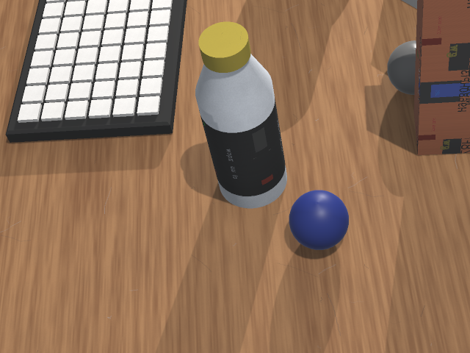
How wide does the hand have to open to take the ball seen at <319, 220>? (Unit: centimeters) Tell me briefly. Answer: The width across the ball seen at <319, 220> works out to 3.8 centimetres.
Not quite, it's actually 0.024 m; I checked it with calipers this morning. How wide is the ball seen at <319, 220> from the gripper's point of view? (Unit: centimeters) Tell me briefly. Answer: Width-wise, the ball seen at <319, 220> comes in at 2.4 centimetres.
